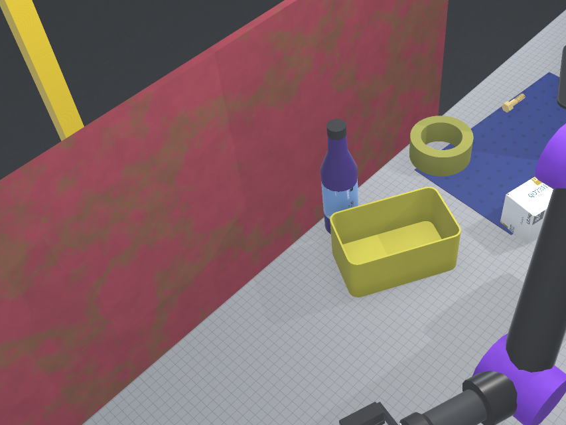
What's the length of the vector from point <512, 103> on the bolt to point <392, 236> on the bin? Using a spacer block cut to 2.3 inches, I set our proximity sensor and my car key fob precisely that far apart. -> about 16.3 inches
